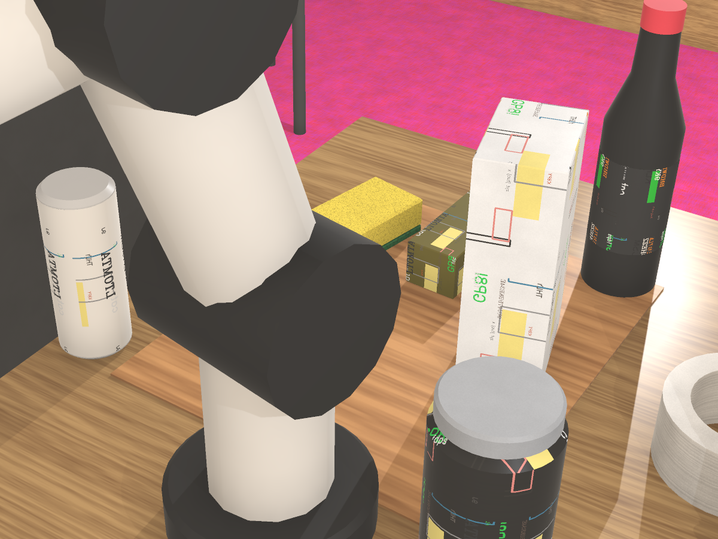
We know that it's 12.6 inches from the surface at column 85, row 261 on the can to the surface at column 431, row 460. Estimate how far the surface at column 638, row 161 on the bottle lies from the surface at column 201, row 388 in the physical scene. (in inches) I get 16 inches.
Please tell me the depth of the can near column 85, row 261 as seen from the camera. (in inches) The camera is 32.8 inches from the can near column 85, row 261.
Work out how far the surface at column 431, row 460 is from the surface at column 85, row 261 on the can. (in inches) You said it's 12.6 inches.
